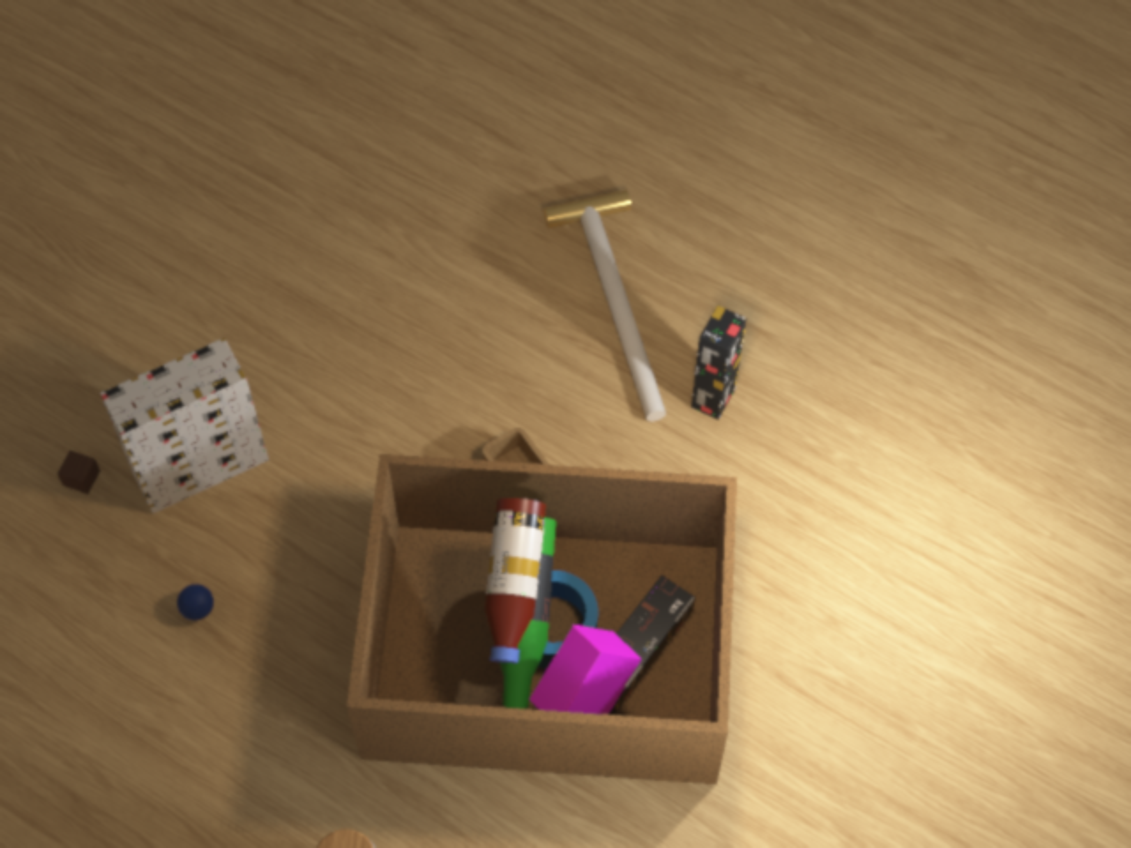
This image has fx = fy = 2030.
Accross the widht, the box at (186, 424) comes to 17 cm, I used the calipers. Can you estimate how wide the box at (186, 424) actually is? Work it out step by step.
Actual size ~ 17.0 cm (given)
No estimate is needed, so the answer is 17.0 cm.
